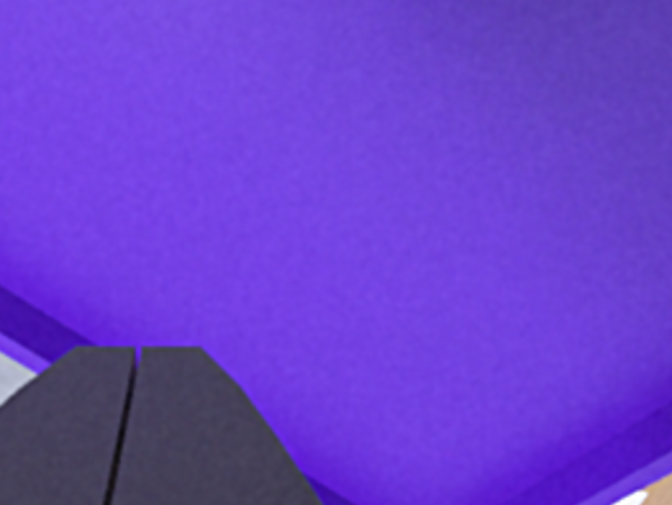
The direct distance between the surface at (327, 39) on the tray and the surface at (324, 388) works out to 10 centimetres.
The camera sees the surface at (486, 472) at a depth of 29 centimetres.
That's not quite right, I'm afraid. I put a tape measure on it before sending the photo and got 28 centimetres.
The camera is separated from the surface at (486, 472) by 28 centimetres.
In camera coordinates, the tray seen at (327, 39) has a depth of 21 centimetres.
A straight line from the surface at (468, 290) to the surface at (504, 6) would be 7 centimetres long.
